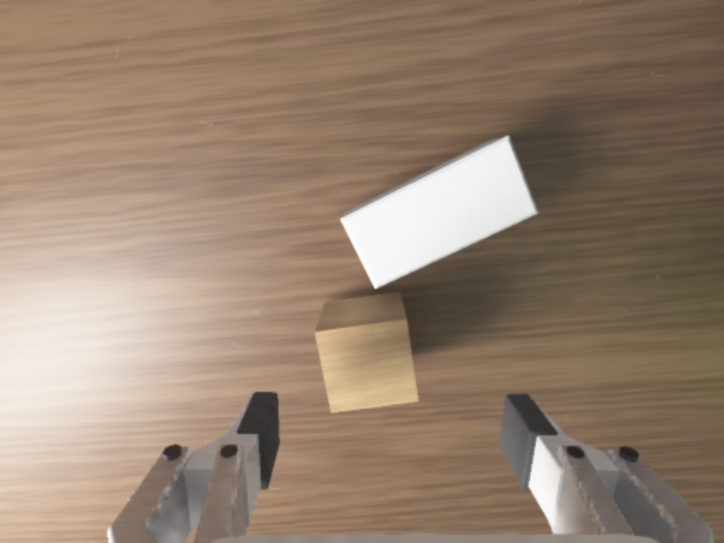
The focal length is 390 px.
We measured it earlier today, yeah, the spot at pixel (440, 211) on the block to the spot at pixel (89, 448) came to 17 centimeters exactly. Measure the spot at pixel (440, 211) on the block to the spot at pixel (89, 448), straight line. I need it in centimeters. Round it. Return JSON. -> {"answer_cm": 17}
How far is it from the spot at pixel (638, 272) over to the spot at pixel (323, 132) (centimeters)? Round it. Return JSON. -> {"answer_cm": 12}
